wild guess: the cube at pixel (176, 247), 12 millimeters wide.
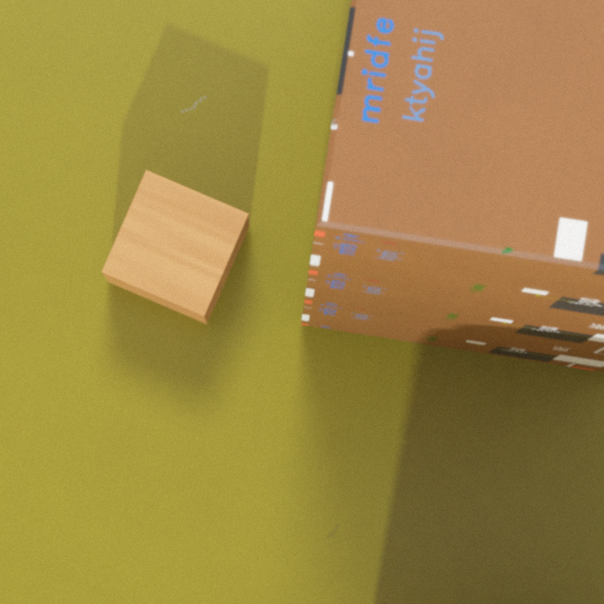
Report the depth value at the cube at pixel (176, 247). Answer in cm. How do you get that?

Real span: about 2.4 cm
Endpoints: (123, 224), (230, 270)
Span in the image = sqrt((230 - 123)^2 + (270 - 224)^2) = 116 px
Focal length: about 2680 px
Distance = focal length * real span / span in the image = 2680 * 2.4 / 116 = 55.4 cm
